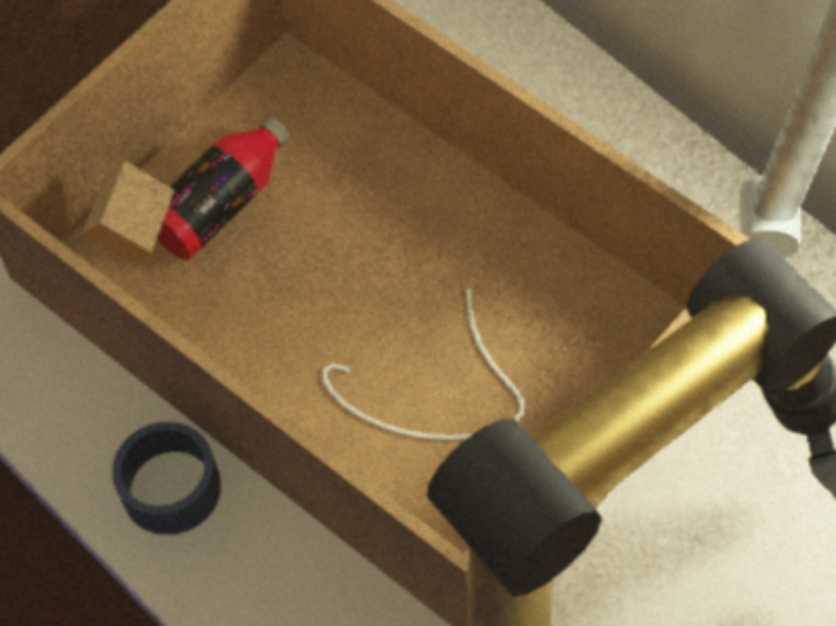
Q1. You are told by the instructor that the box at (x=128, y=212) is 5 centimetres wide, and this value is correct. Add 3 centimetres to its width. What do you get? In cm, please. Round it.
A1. 8 centimetres

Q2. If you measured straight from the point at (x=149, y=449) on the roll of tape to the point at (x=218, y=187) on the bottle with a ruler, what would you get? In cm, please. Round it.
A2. about 21 centimetres

